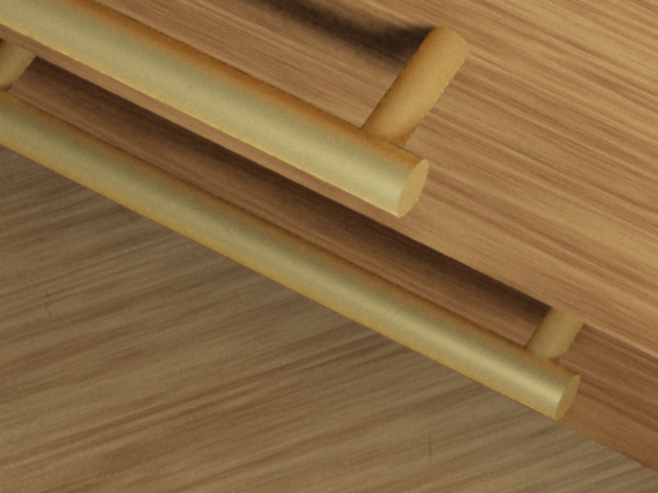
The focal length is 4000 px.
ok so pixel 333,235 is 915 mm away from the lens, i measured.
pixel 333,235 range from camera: 915 mm
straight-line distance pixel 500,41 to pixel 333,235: 226 mm
